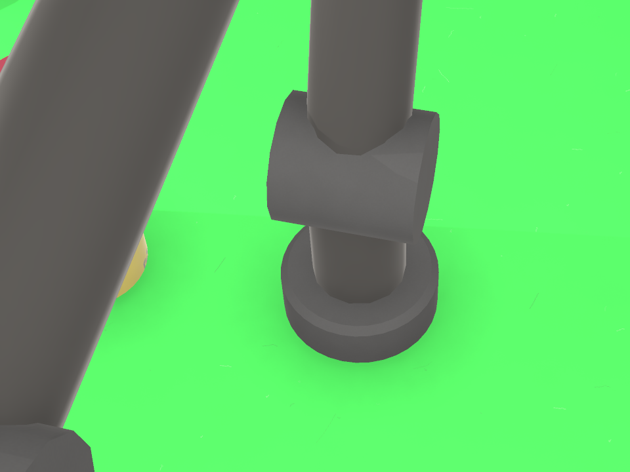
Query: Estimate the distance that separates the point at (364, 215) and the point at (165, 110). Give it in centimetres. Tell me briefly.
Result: Approximately 27.4 centimetres.
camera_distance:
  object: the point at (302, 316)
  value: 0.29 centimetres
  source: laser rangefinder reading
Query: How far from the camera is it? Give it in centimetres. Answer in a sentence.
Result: Roughly 66.7 centimetres. The 0.29 centimetres figure must have the wrong number or unit.
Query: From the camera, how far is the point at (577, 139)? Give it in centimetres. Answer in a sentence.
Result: It's 77.2 centimetres away.
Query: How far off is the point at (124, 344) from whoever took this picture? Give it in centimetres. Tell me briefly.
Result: Close to 70 centimetres.
